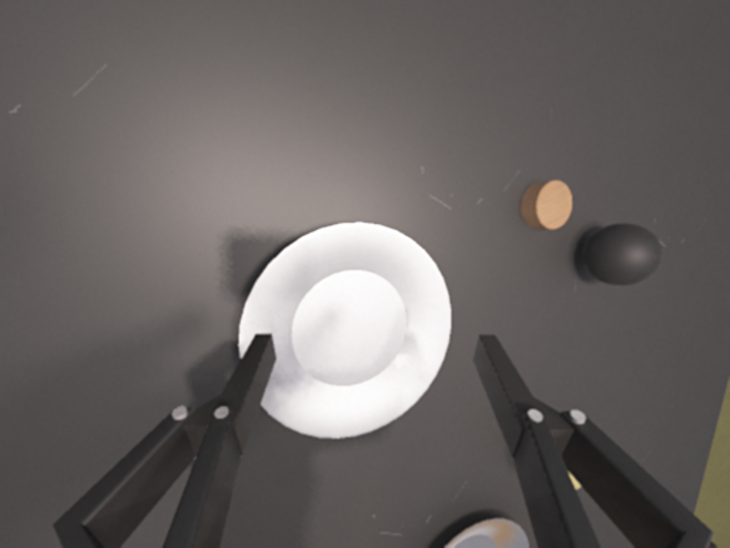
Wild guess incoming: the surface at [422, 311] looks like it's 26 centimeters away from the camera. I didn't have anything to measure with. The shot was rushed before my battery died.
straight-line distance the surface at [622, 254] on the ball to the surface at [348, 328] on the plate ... 27.8 centimeters
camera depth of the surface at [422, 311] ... 29.3 centimeters
